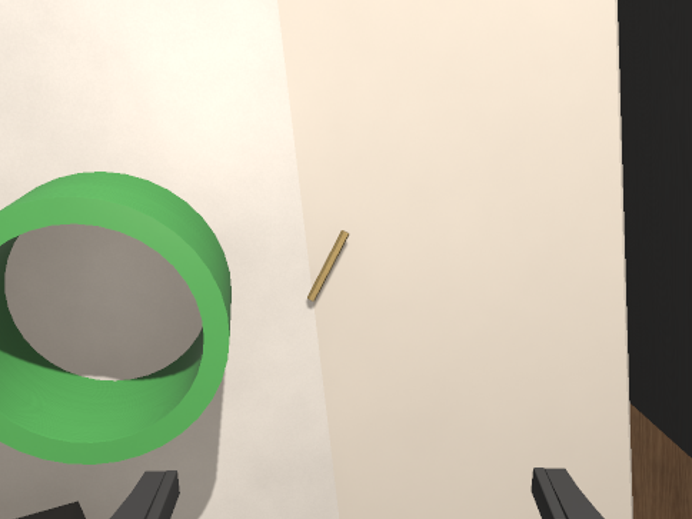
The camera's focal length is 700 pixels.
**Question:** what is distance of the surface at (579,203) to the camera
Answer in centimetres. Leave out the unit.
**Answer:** 29

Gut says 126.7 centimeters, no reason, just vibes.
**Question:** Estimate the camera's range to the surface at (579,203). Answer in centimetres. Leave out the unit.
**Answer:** 29

